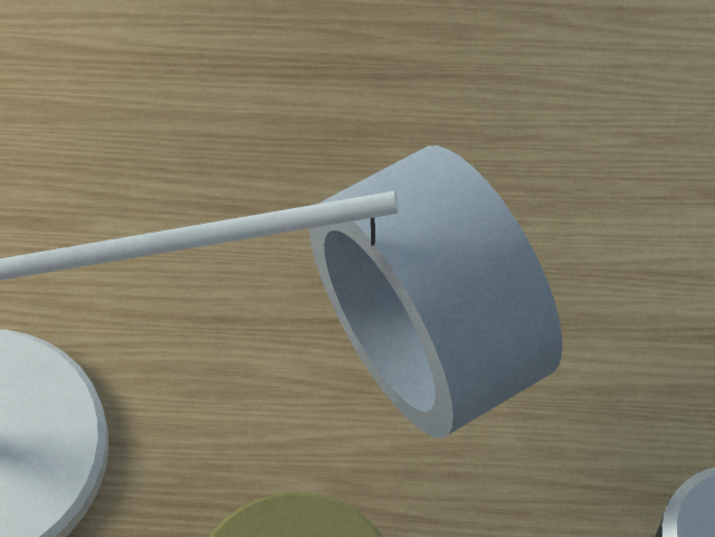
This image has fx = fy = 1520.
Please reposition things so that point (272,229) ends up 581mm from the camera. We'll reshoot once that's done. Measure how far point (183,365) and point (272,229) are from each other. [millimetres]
190mm
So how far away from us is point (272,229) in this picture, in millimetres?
509mm
